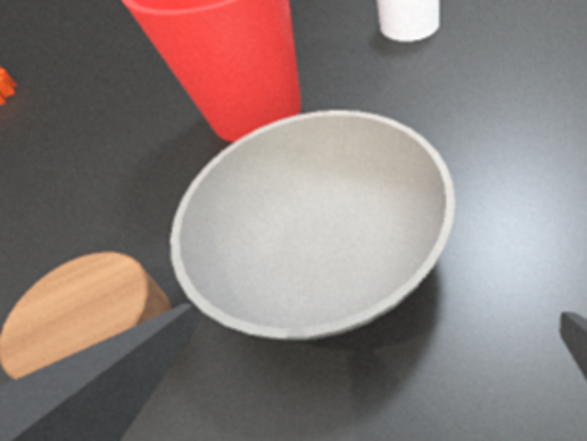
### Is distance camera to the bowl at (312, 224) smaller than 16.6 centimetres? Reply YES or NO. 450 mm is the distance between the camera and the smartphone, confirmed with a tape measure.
NO

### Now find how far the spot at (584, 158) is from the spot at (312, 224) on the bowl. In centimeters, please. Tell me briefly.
Around 13.1 centimetres, point to point.

